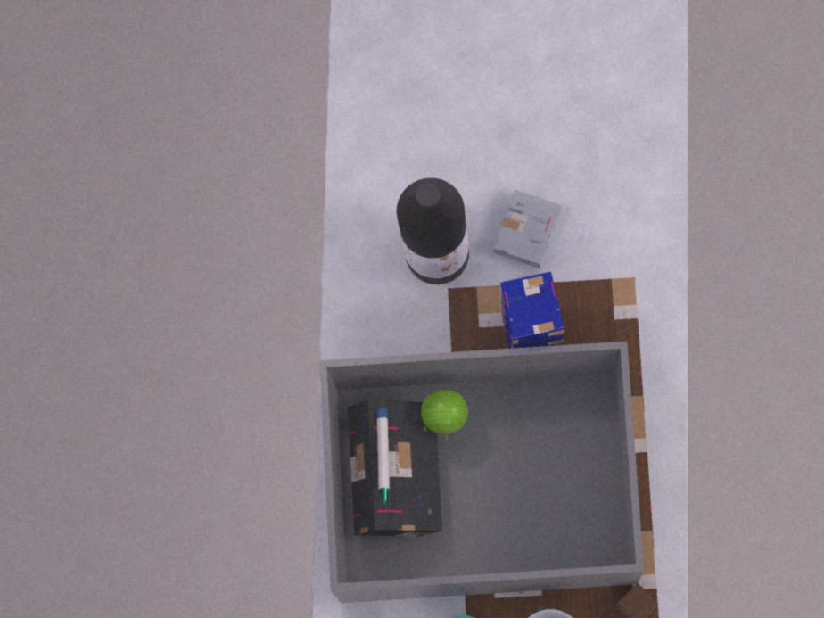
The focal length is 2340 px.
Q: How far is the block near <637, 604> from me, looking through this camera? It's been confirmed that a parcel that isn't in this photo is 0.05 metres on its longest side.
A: 3.11 metres
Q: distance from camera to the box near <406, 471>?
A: 3.1 metres
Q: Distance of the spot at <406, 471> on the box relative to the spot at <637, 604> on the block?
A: 0.35 metres
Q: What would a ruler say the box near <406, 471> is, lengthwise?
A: 0.18 metres
